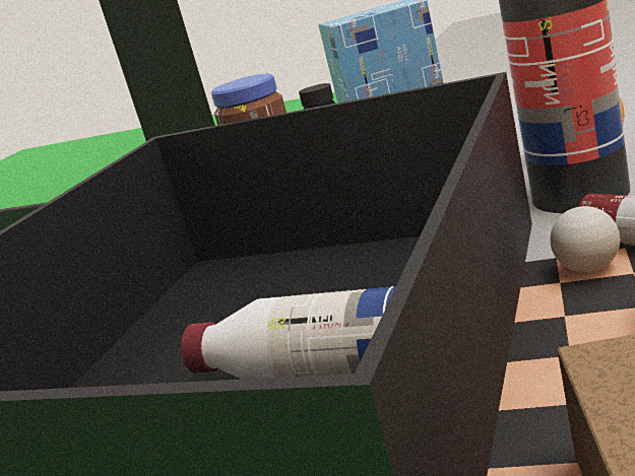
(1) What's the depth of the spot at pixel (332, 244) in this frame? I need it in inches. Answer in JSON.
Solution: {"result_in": 26.3}
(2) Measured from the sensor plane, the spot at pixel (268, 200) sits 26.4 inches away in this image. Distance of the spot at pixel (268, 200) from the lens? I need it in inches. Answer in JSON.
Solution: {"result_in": 26.4}
